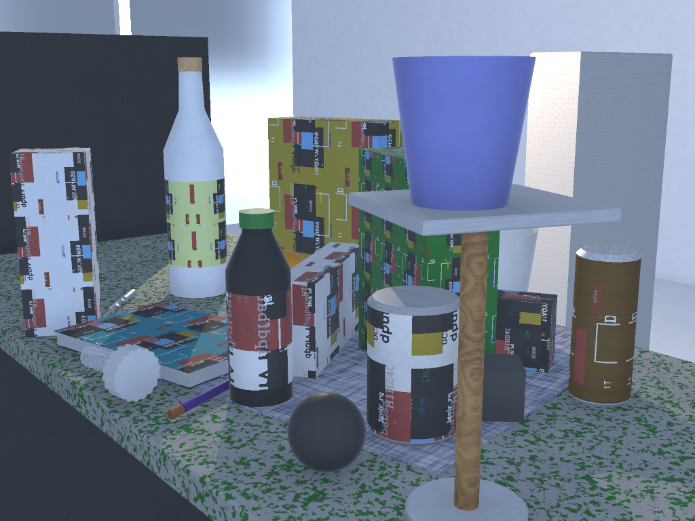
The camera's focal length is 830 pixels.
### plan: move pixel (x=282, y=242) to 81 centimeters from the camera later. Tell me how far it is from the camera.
110 centimeters.

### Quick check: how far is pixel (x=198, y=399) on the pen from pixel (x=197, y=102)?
46.1 centimeters.

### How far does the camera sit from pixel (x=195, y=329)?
87.4 centimeters.

